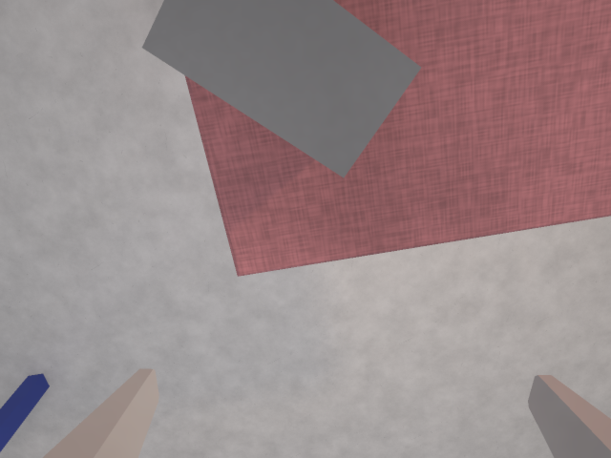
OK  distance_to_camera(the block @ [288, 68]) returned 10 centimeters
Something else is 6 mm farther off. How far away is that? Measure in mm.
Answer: 106 mm
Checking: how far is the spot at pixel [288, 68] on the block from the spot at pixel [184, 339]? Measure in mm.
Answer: 782 mm
